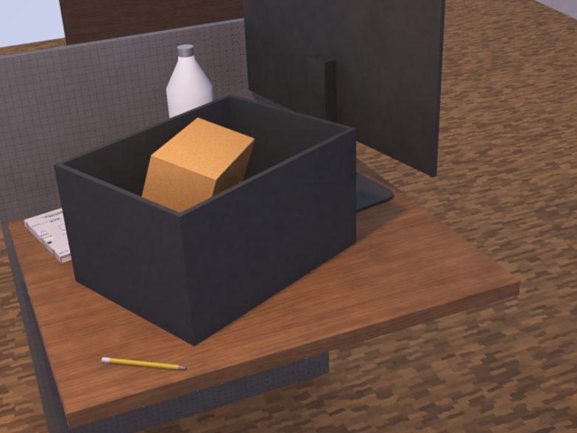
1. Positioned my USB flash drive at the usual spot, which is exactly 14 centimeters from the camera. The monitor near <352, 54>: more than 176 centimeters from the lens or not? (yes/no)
no
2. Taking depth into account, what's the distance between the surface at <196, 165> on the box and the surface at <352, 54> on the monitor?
My estimate is 40 centimeters.
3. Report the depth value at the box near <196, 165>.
That's 129 centimeters.
